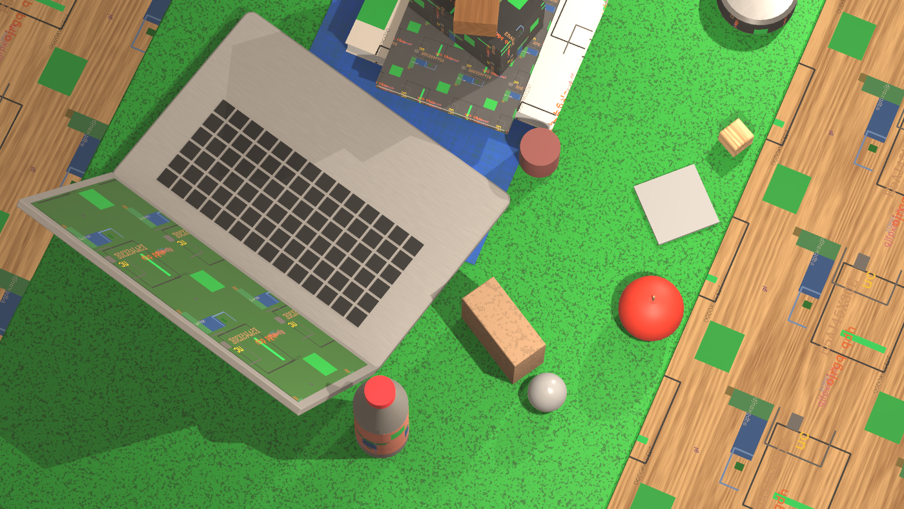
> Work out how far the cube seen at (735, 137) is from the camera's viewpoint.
Approximately 3.18m.
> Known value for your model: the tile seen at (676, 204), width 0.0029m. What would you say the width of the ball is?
Approximately 0.04m.
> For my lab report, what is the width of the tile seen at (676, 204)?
That 0.0029m doesn't fit this picture. I'd estimate 0.07m.
